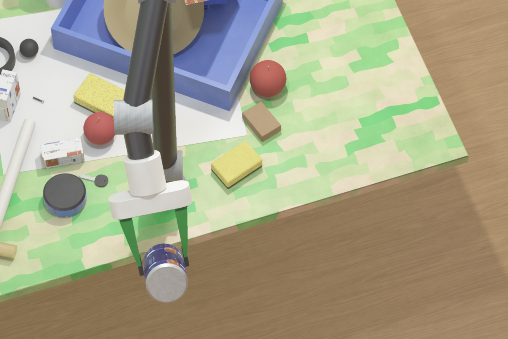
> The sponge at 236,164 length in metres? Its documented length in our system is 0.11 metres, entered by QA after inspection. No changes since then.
The true length of the sponge at 236,164, not its pixel size, is 0.11 metres.
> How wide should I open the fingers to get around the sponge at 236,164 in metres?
Edge to edge, the sponge at 236,164 spans 0.07 metres.
